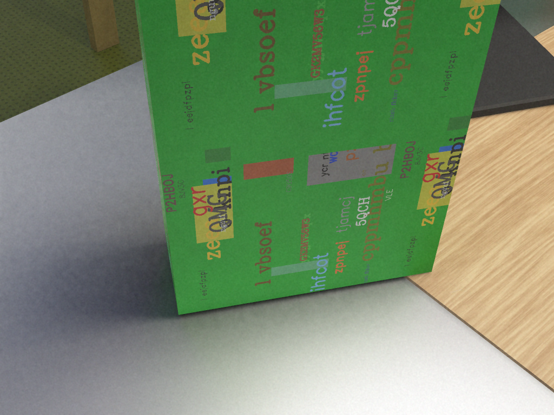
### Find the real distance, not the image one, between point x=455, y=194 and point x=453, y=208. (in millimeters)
About 15 mm, straight-line.

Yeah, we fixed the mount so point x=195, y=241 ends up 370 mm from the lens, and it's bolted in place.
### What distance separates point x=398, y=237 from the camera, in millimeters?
That's 405 mm.

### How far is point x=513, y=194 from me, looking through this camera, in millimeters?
Depth: 487 mm.

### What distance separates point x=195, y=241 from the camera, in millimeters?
According to the information above, 370 mm.

